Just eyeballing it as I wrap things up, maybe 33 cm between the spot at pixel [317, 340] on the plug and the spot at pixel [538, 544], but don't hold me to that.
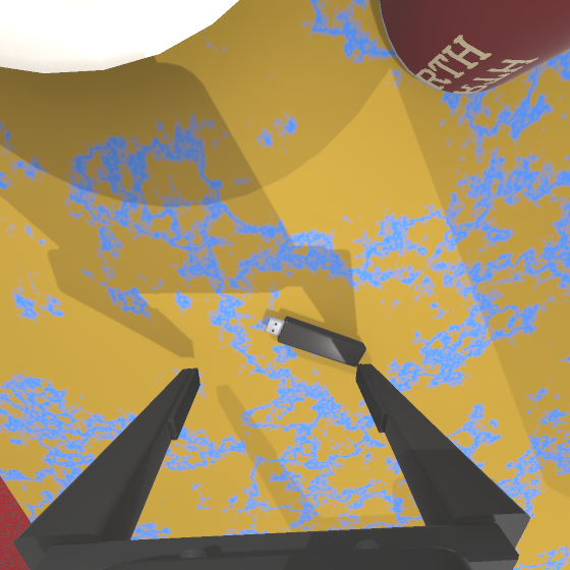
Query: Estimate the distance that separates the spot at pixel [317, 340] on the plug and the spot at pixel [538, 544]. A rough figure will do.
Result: 26 cm
